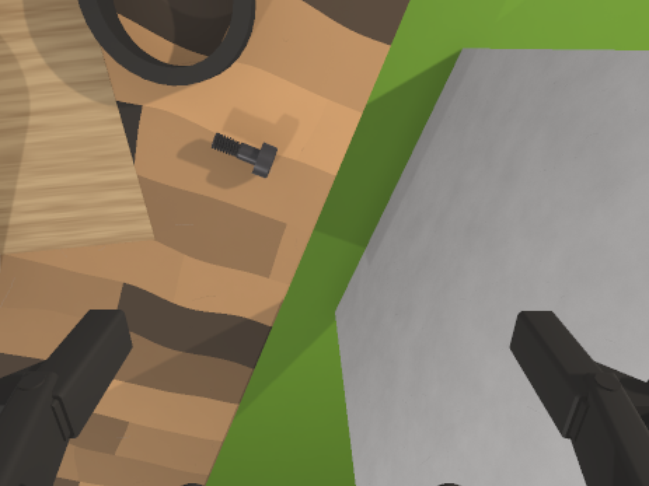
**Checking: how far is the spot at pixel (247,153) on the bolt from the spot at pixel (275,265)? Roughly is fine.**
~10 cm

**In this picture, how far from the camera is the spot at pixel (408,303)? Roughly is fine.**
~69 cm

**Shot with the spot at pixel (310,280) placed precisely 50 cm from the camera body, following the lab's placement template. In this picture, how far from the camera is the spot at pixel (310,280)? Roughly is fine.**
50 cm

